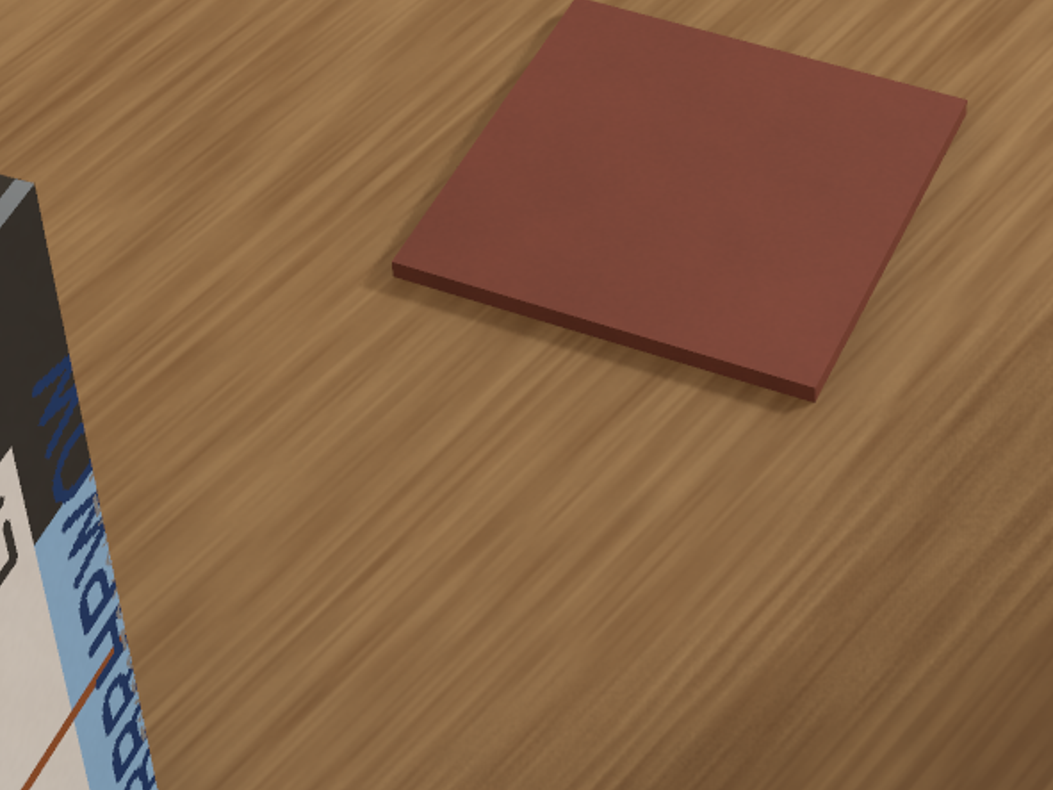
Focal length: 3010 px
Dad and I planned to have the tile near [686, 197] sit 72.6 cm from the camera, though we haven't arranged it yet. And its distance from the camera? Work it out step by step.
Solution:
Physical size ≈ 5.7 cm
Edge pixels: (486, 130), (893, 252)
Size in the image = √((893 − 486)² + (252 − 130)²) = 425 px
Depth = focal length × physical size ÷ size in the image = 3010 × 5.7 ÷ 425 = 40.4 cm
